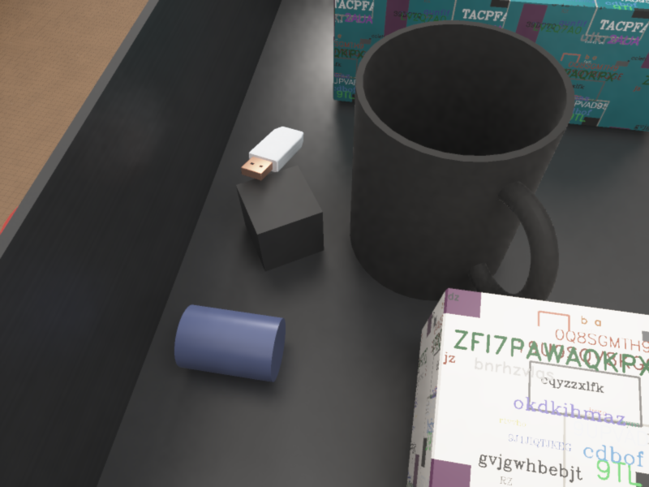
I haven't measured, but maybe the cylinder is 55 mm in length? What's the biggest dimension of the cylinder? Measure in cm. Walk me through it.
Depth ≈ 23.7 cm
Endpoints: (176, 333), (282, 350)
Apparent size = √((282 - 176)² + (350 - 333)²) = 107 px
Focal length ≈ 530 px
Real size = depth × apparent size / focal length = 23.7 × 107 / 530 = 4.8 cm
